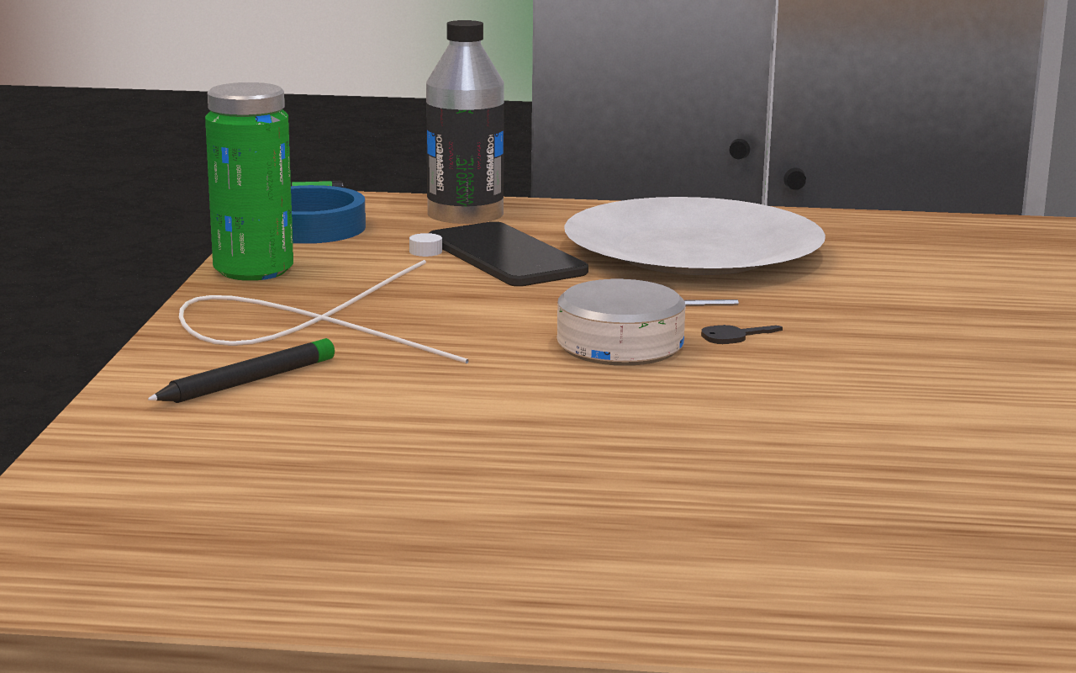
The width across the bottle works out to 6 cm.
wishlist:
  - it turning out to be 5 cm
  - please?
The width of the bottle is 6 cm.
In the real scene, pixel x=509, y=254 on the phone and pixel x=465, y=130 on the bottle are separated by 14 cm, point to point.
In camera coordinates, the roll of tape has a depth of 140 cm.
